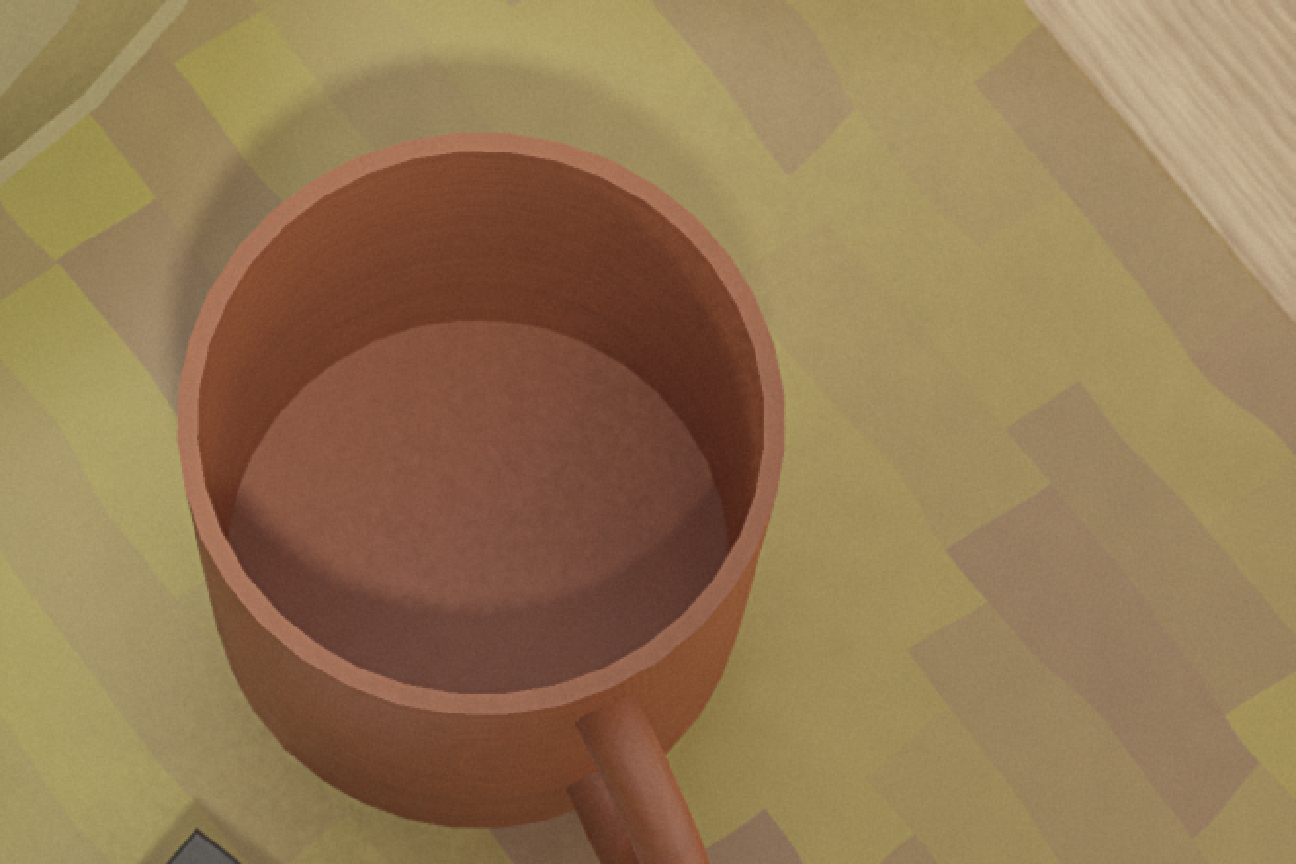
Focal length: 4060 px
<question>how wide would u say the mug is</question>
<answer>About 8.2 cm.</answer>
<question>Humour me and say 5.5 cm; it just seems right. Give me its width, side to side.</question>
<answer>Just about 8.2 cm.</answer>
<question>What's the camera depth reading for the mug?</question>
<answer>It's roughly 66.8 cm from the lens.</answer>
